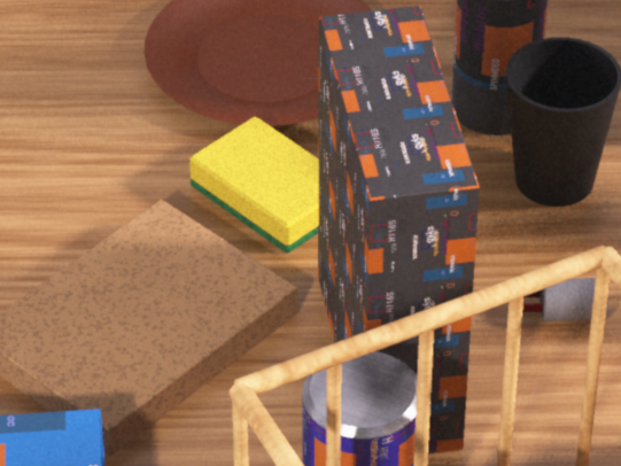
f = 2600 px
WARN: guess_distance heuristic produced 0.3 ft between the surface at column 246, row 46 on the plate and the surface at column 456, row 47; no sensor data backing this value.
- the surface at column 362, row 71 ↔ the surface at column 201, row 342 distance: 0.7 ft
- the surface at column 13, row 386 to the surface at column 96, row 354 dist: 0.2 ft
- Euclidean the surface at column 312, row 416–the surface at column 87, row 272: 0.9 ft
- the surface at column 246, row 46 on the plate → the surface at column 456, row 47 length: 0.5 ft
